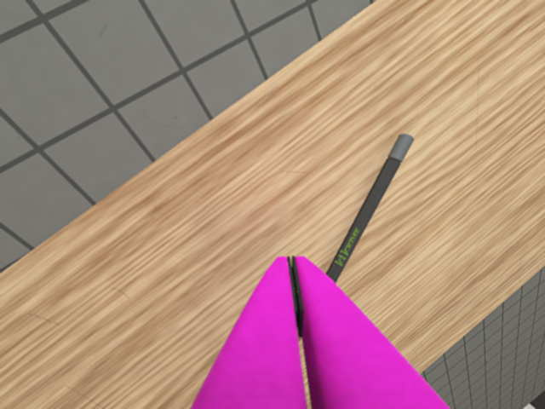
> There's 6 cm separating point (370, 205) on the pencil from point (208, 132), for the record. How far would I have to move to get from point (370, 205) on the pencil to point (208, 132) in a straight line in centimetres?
6 cm.
